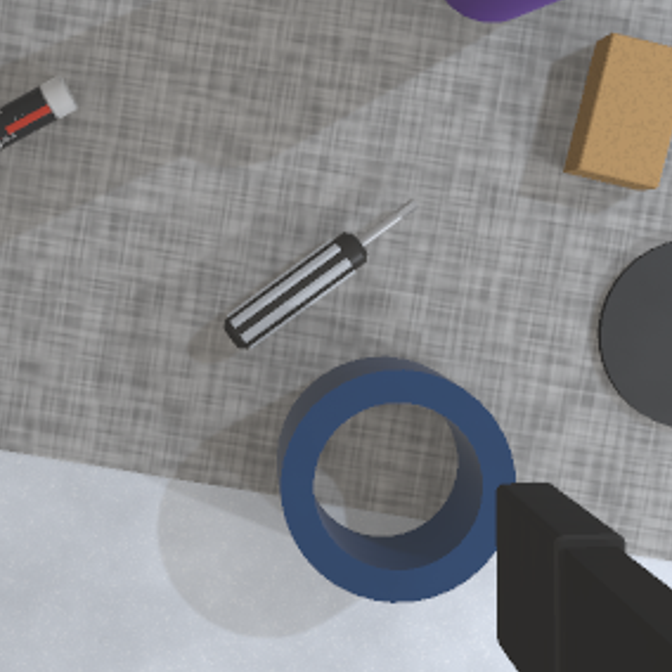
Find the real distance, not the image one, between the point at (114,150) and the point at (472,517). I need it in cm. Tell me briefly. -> ~24.3 cm
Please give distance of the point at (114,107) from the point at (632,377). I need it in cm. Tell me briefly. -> I'd say 28.9 cm.
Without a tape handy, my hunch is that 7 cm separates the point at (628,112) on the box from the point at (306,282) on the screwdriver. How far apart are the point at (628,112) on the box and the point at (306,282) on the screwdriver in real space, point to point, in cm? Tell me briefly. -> I'd say 17.1 cm.
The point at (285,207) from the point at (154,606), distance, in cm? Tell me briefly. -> About 21.3 cm, straight-line.
